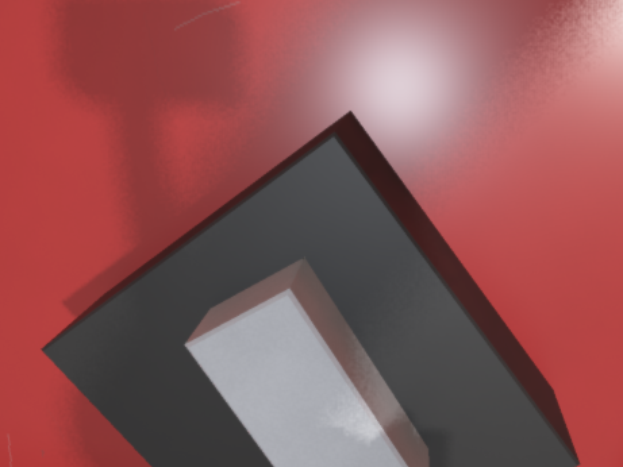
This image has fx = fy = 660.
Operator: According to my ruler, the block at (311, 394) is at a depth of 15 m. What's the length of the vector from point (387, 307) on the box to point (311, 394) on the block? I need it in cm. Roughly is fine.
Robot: 3 centimetres
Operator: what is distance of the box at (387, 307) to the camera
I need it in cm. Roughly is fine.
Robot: 17 centimetres
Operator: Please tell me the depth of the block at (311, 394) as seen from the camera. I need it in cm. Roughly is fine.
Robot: Roughly 15 centimetres. The 15 m figure must have the wrong number or unit.
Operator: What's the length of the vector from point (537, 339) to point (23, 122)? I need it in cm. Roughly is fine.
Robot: 18 centimetres
